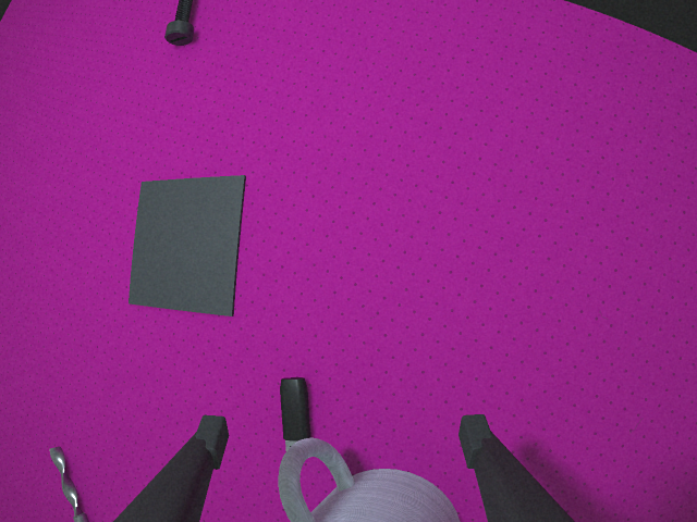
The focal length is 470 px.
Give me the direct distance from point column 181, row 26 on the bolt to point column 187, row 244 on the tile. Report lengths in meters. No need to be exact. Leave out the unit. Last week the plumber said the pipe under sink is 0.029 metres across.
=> 0.17
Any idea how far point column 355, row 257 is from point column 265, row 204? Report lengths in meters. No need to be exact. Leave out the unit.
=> 0.07
